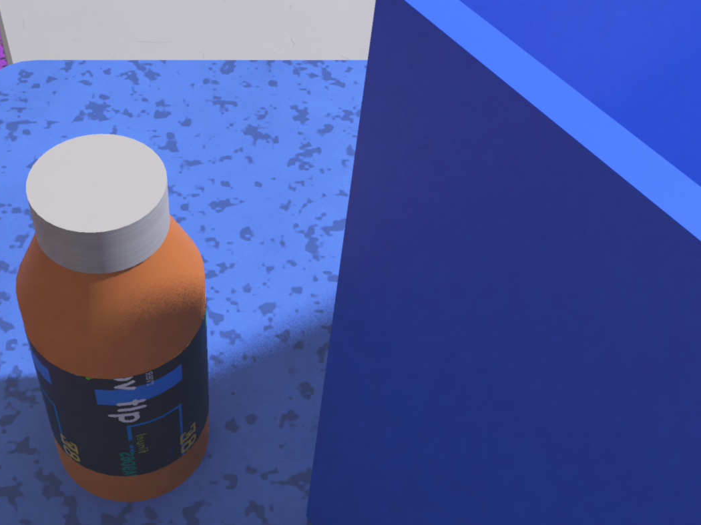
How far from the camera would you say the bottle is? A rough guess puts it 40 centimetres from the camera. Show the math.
True size ≈ 4.3 cm
Endpoints: (27, 340), (205, 294)
Apparent size = √((205 - 27)² + (340 - 294)²) = 184 px
Focal length ≈ 960 px
Distance = focal length × true size / apparent size = 960 × 4.3 / 184 = 22.4 cm
